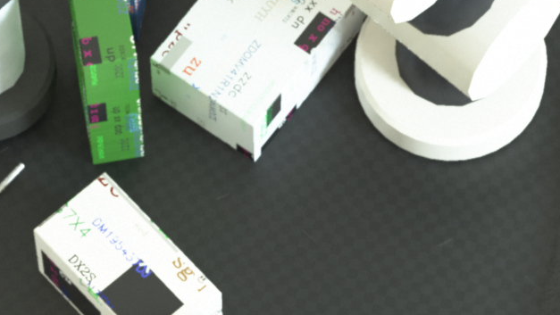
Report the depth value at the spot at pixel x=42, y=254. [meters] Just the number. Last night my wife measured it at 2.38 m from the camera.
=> 2.38
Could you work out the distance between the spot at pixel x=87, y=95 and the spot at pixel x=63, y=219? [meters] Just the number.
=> 0.07
